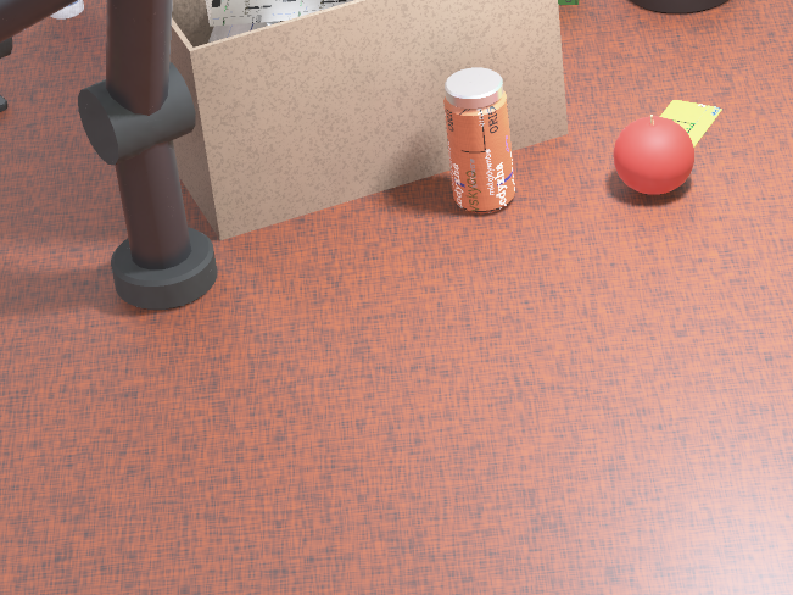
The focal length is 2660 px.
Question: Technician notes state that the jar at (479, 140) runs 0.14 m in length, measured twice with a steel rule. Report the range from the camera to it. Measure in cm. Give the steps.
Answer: Actual span = 14.0 cm (as stated)
Opposite edges: (472, 69), (486, 212)
Span in the image = √((486 - 472)² + (212 - 69)²) = 144 px
Depth = focal length × actual span / span in the image = 2660 × 14.0 / 144 = 258.6 cm
